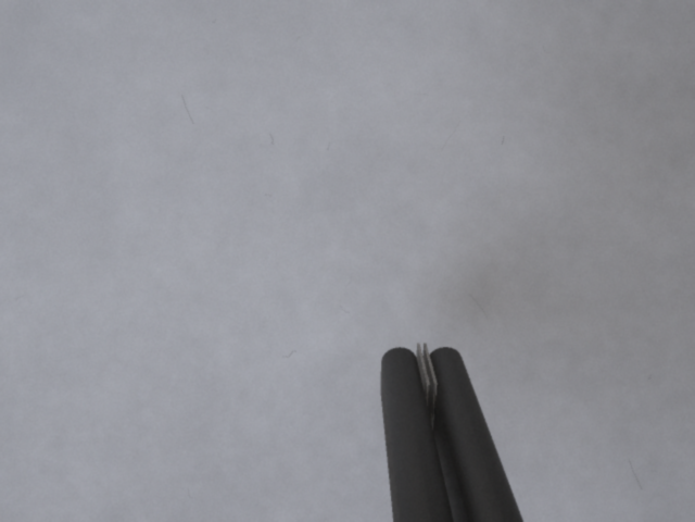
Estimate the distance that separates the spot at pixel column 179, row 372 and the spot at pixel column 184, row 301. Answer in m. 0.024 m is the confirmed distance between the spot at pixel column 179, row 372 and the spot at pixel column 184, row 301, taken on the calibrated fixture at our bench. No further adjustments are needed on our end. 0.024 m.
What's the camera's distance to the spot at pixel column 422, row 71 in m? Around 0.182 m.
